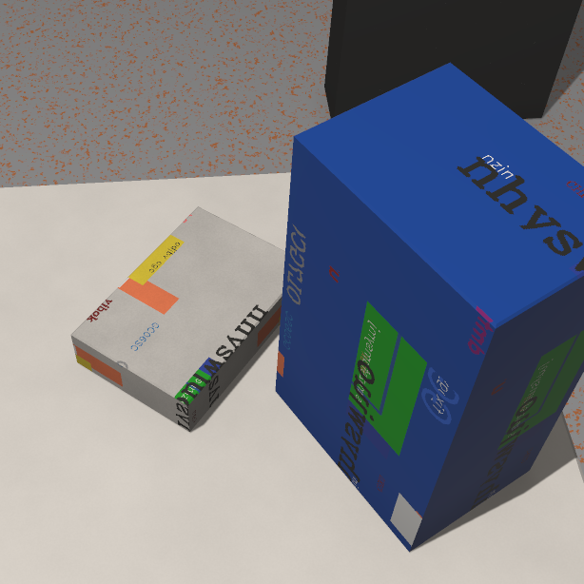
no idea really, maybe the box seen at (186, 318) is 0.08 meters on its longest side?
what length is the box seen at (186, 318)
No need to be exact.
0.1 meters.
